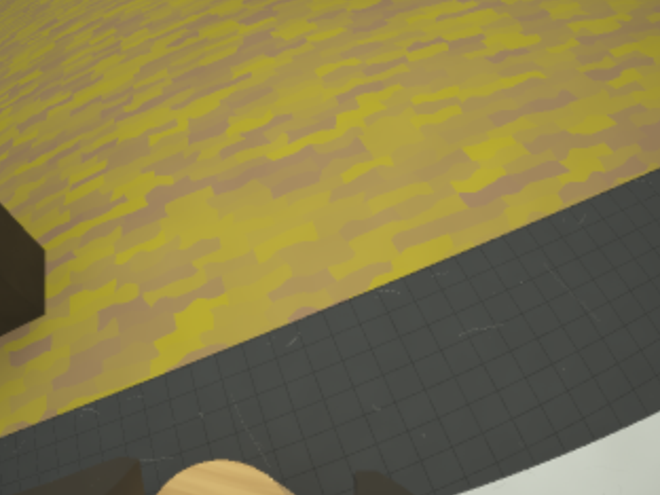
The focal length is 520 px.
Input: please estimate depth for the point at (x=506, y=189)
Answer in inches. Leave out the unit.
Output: 44.6
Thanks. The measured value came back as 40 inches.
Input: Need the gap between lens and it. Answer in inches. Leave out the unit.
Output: 40
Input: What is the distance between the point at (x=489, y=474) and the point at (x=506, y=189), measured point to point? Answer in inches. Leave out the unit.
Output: 36.2
